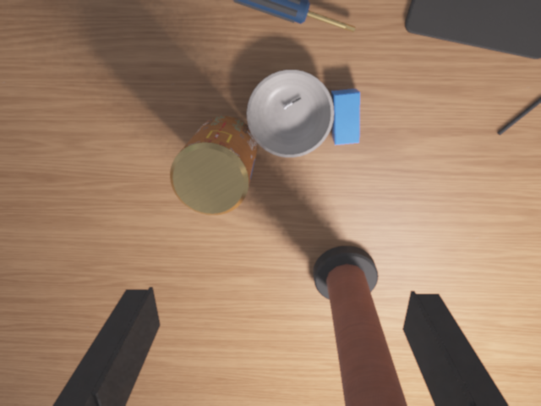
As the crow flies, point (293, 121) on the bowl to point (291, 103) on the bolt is 22 millimeters.
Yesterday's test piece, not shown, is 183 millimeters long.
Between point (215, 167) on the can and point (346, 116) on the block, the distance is 157 millimeters.
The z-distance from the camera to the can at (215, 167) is 303 millimeters.
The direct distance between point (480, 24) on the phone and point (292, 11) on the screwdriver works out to 187 millimeters.
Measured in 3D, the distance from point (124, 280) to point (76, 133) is 229 millimeters.
